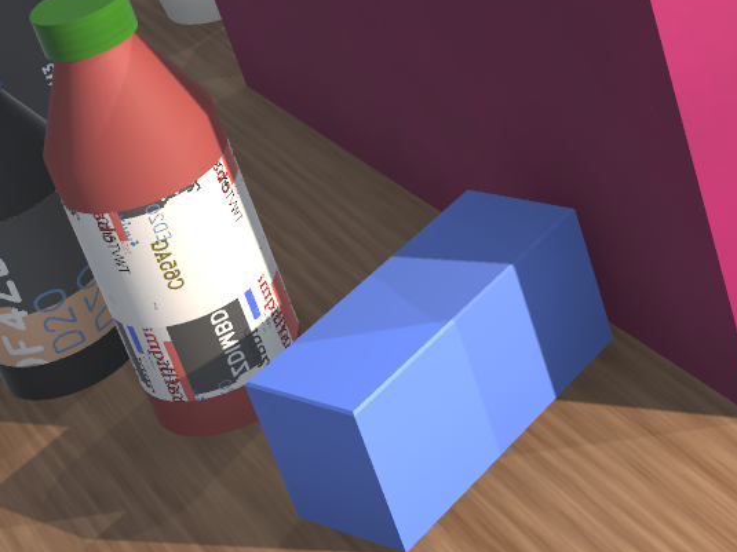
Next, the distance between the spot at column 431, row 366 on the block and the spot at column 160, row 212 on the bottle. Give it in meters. Approximately 0.106 metres
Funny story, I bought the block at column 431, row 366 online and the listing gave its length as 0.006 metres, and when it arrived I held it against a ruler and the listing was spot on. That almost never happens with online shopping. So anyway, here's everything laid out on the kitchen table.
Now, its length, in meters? Roughly 0.119 metres. The 0.006 metres figure must have the wrong number or unit.
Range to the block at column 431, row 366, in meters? Approximately 0.591 metres
